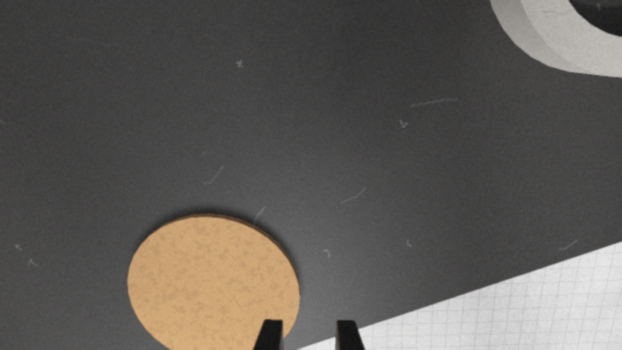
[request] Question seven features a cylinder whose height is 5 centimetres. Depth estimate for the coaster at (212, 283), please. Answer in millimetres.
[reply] 199
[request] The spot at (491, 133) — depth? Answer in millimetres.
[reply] 174
